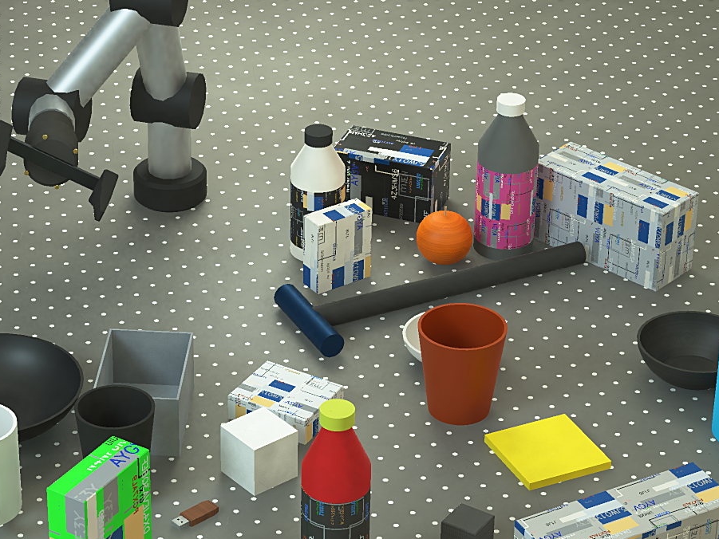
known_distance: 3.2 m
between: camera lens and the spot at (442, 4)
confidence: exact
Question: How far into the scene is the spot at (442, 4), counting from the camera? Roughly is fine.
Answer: 3.2 m.

